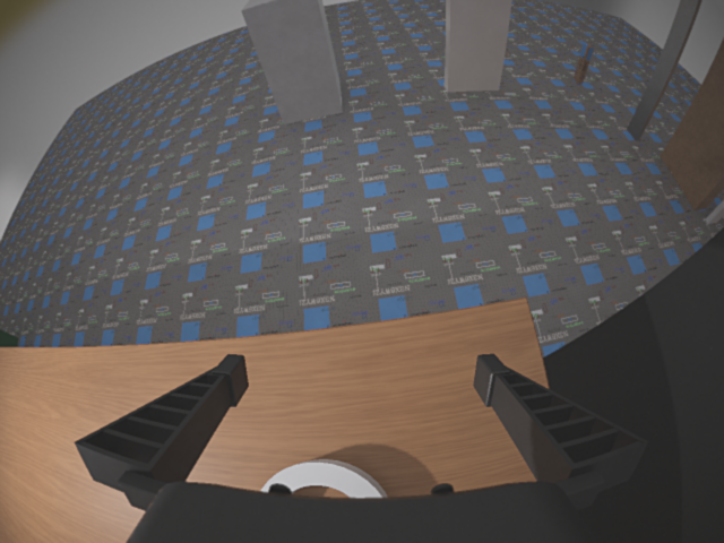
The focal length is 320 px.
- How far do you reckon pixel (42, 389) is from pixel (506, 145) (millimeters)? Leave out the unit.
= 2030
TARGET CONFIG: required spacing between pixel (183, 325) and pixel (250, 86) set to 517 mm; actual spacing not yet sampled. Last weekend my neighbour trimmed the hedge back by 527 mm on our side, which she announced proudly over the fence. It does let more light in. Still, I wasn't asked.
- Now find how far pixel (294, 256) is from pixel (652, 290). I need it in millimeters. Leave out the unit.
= 1309
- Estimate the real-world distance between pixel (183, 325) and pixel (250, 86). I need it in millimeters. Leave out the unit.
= 1978
